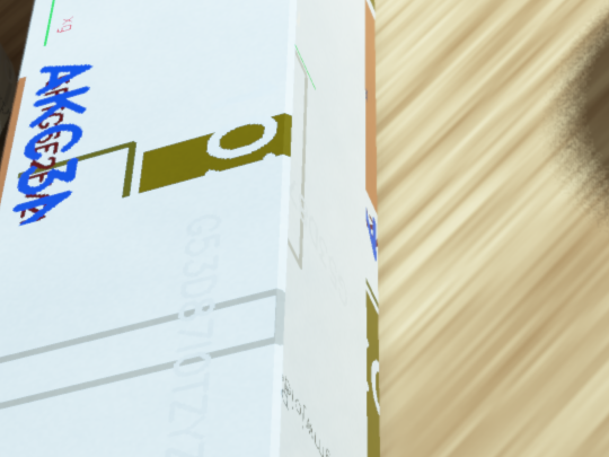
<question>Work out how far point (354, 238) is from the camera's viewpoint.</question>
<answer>It's roughly 0.29 metres from the lens.</answer>
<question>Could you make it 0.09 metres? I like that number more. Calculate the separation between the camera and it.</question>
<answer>Looks like 0.29 metres.</answer>
